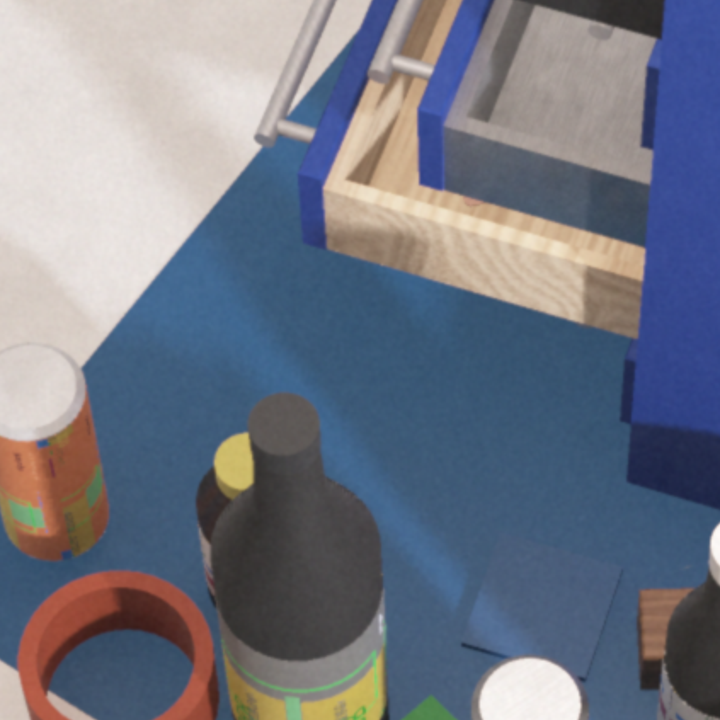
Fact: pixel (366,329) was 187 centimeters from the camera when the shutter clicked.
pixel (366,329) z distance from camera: 187 centimeters.
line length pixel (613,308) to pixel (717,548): 22 centimeters.
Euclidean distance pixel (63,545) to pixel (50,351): 12 centimeters.
